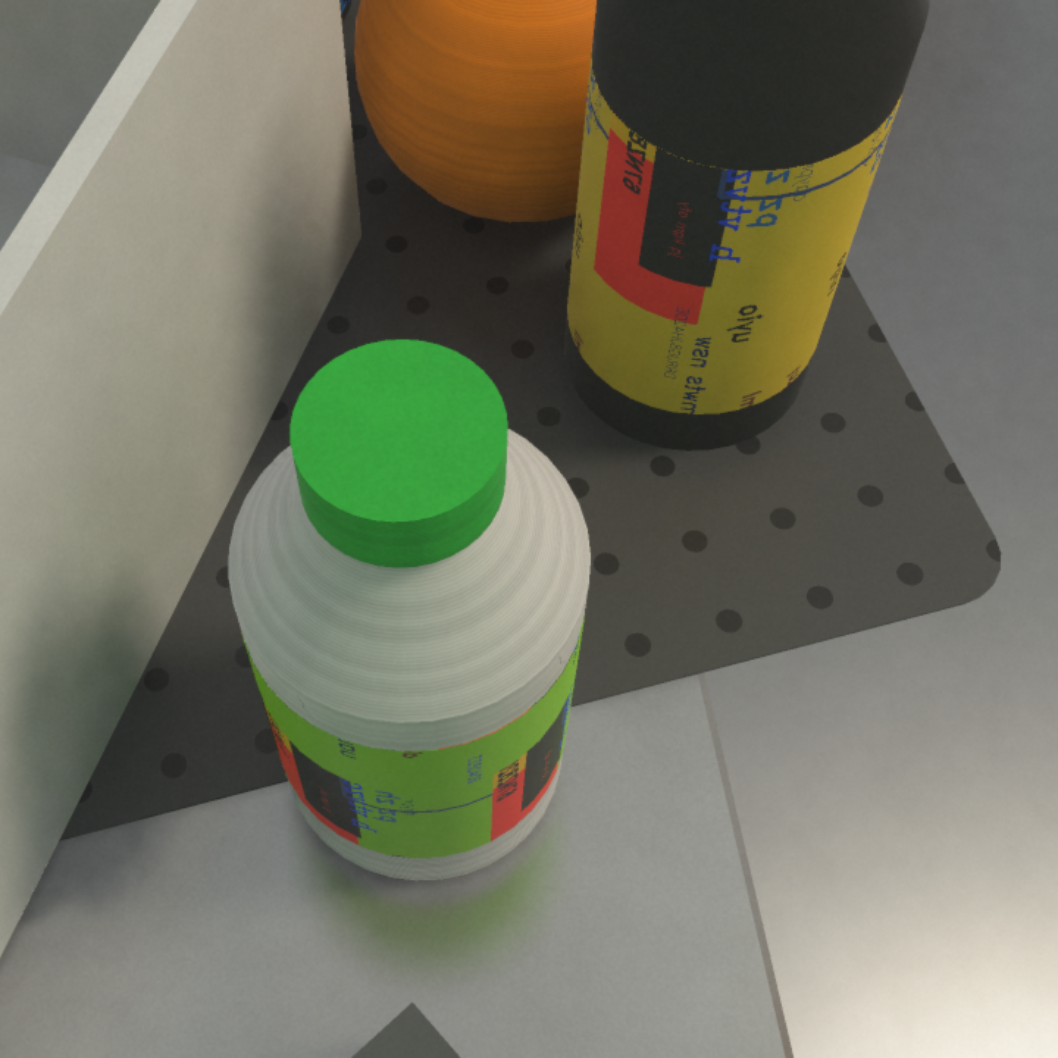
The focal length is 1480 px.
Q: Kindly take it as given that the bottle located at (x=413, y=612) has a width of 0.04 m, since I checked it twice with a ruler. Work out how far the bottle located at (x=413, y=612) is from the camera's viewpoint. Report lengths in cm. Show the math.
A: Real size: about 4.0 cm (given)
Edges: (230, 582), (581, 636)
Apparent size = sqrt((581 - 230)^2 + (636 - 582)^2) = 355 px
Distance from the camera = focal length * real size / apparent size = 1480 * 4.0 / 355 = 16.7 cm
